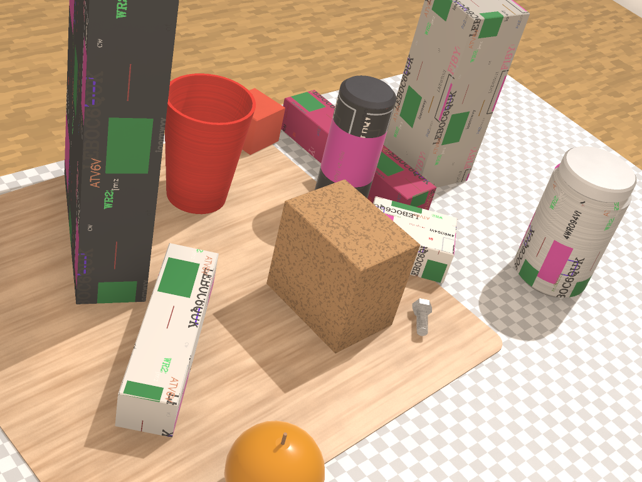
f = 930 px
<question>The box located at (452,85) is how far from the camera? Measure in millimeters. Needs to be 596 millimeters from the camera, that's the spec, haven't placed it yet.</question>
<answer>~896 millimeters</answer>
